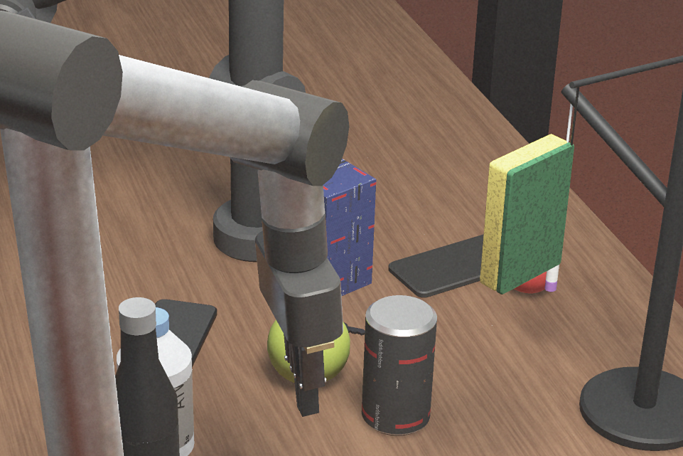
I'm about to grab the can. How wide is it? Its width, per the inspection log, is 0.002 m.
Roughly 0.06 m. The 0.002 m figure must have the wrong number or unit.
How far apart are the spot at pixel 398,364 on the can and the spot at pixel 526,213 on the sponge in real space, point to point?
about 0.25 m
